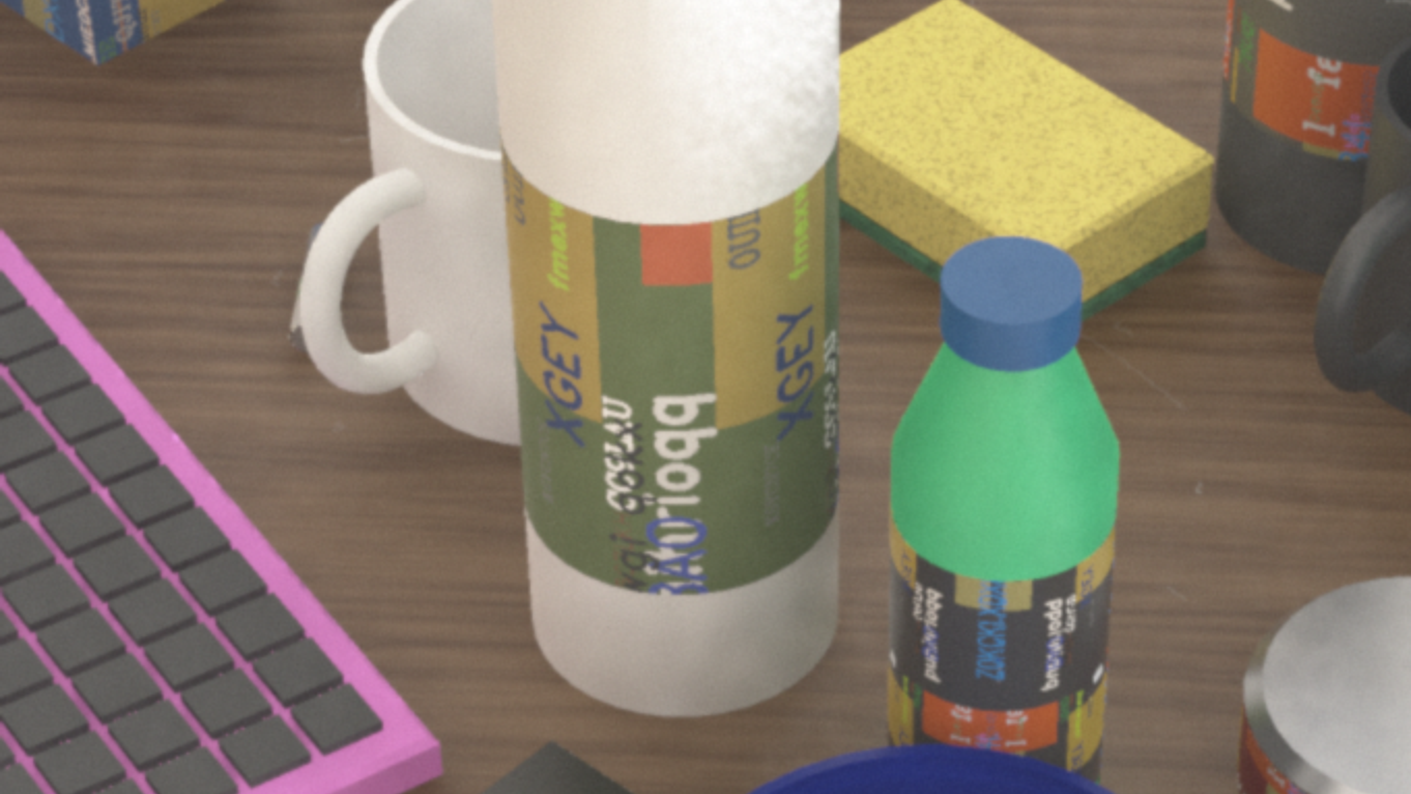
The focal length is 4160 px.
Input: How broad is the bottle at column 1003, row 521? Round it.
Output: 5 centimeters
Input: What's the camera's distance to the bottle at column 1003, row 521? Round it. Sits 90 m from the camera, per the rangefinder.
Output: That 90 m doesn't fit this picture. I'd estimate 90 centimeters.
